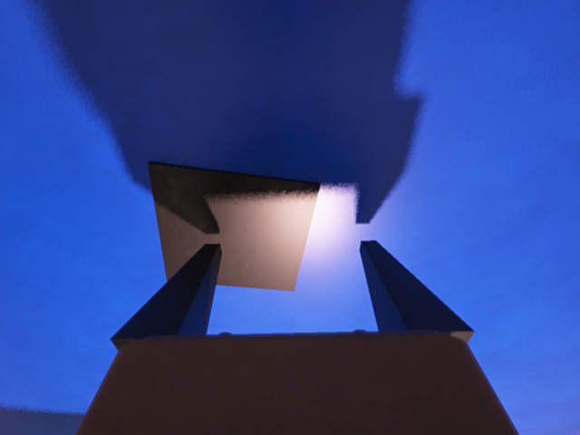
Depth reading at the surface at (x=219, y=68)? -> roughly 9.6 cm
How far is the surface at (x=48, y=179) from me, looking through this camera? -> roughly 12 cm
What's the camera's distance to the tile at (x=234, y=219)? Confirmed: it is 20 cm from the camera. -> 20 cm
